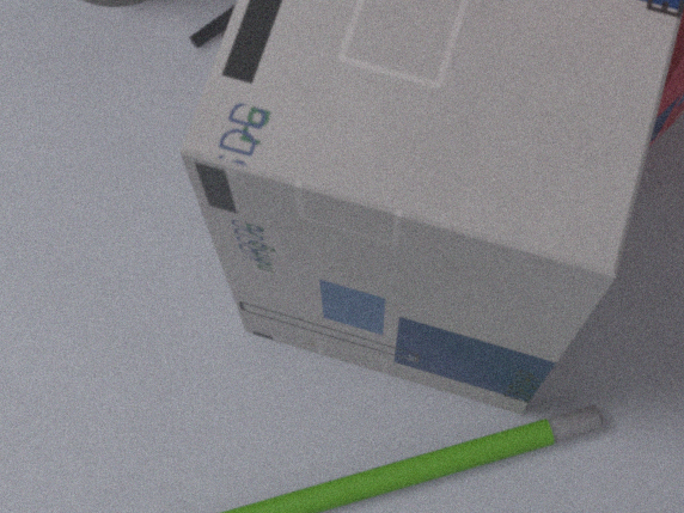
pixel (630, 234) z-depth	13.7 inches.
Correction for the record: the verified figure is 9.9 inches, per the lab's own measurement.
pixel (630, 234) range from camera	9.9 inches.
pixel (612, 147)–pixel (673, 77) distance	2.4 inches.
